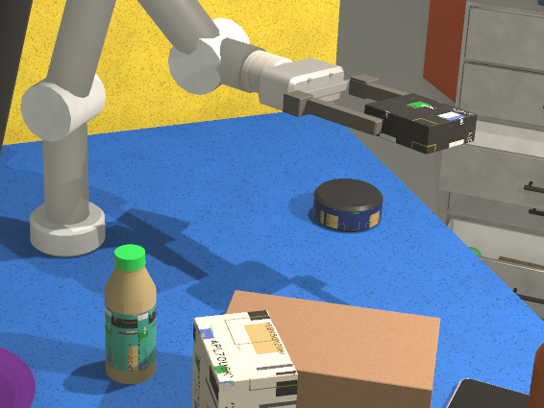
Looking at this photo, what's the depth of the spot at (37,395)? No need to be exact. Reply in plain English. The camera sees the spot at (37,395) at a depth of 128 centimeters.
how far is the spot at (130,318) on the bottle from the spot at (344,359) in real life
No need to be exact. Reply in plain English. Taking depth into account, the spot at (130,318) on the bottle and the spot at (344,359) are 22 centimeters apart.
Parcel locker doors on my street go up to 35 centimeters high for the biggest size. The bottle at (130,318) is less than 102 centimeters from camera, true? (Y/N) N.
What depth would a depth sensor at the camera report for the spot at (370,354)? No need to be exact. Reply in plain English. Seen from the camera, the spot at (370,354) lies at a depth of 121 centimeters.
